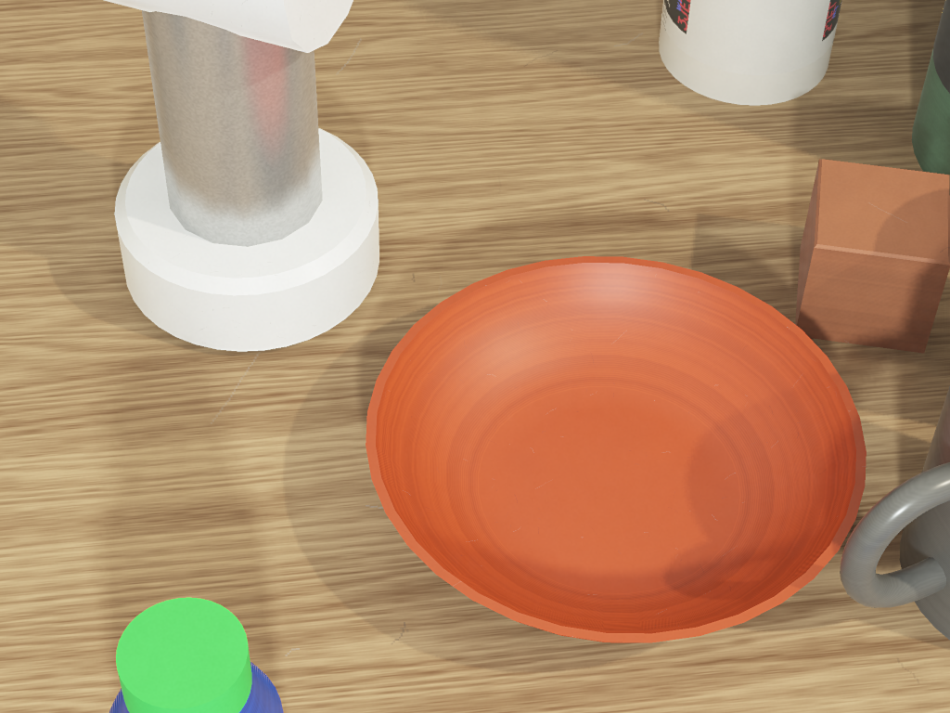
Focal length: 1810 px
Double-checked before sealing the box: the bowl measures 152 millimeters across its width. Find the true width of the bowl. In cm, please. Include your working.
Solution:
Actual size ≈ 15.2 cm (as stated)
There's nothing to calculate: the width is 15.2 cm.
